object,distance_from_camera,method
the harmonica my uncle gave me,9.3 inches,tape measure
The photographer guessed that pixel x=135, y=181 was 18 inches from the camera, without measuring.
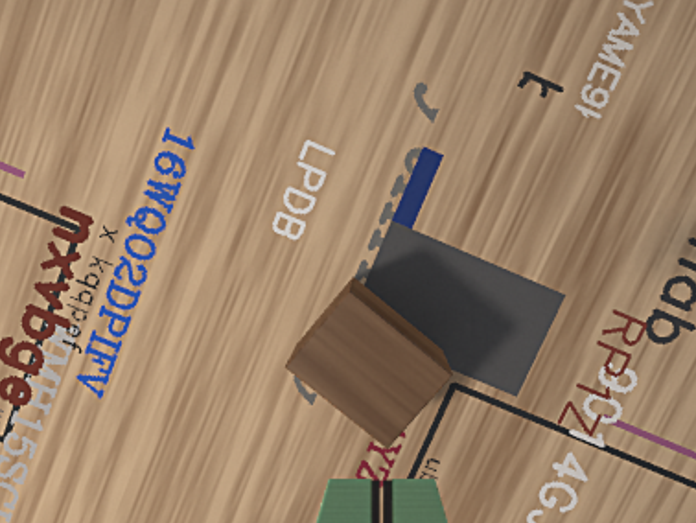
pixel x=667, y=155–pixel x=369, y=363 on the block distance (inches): 6.2
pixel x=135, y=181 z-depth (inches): 10.9
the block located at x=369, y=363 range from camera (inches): 9.4
